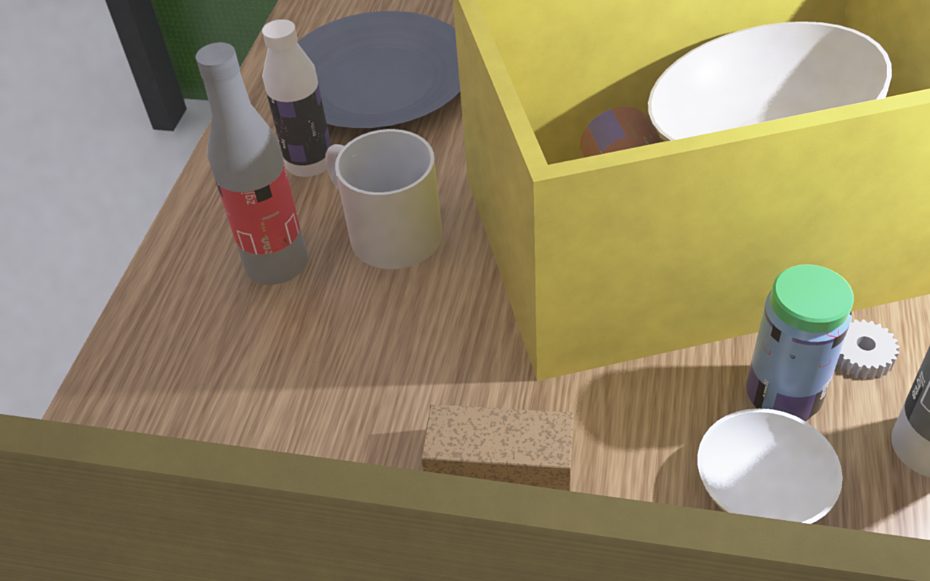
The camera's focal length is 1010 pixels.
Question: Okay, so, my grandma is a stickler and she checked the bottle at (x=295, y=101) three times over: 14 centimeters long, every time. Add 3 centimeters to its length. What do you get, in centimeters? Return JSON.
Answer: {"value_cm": 17}

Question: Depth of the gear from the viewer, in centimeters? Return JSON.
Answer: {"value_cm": 70.3}

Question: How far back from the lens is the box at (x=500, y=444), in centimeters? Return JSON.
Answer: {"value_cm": 65.4}

